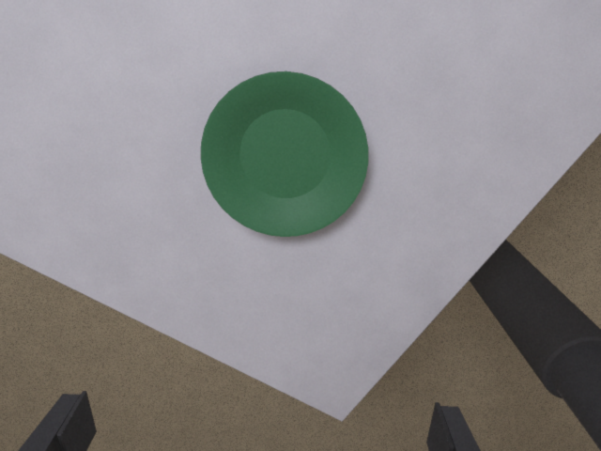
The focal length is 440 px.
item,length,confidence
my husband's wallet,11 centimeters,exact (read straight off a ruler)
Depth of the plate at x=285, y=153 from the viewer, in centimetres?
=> 41.3 centimeters
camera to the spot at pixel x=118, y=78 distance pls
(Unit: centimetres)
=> 39.1 centimeters
